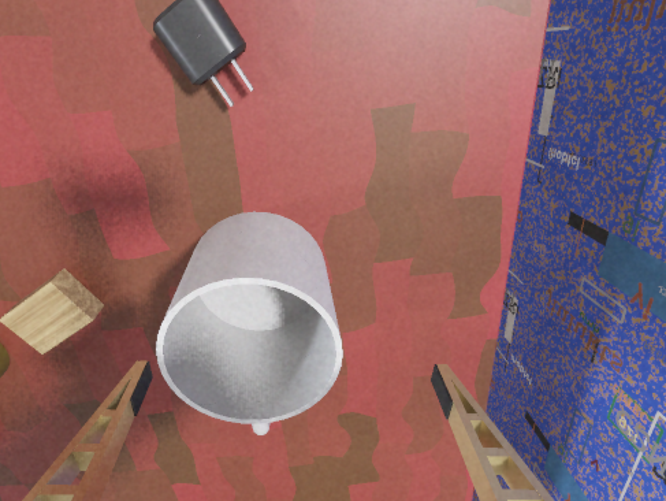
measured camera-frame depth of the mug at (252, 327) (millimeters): 279
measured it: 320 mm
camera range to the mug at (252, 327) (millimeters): 320
